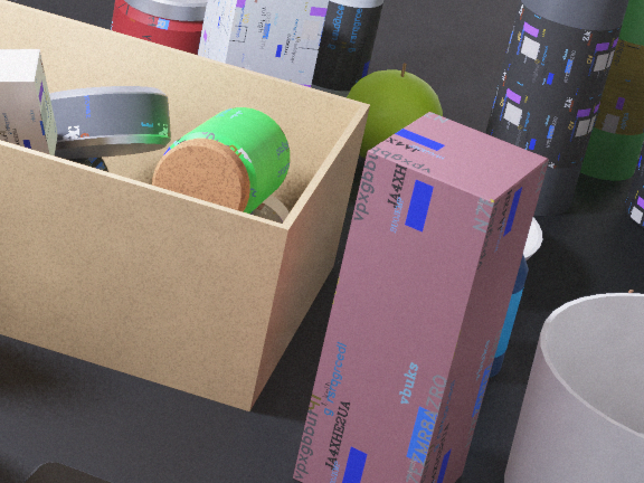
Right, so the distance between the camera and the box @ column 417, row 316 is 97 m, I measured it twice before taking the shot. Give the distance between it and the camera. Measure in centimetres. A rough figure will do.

I think there's been a mix-up: it looks like 97 cm, not 97 m.

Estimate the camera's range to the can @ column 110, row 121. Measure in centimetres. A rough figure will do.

Approx. 114 cm

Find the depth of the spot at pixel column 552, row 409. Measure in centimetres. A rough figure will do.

Approx. 101 cm

